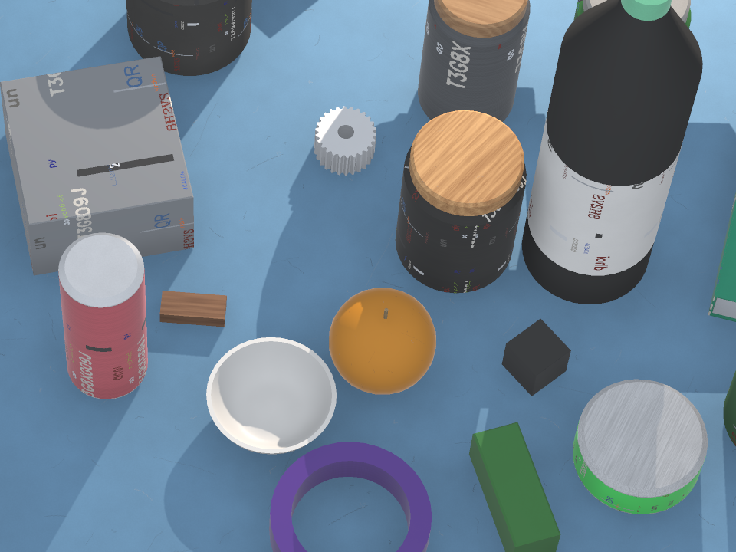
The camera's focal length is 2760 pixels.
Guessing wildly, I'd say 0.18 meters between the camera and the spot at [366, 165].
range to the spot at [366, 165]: 1.91 meters
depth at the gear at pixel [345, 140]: 1.9 meters
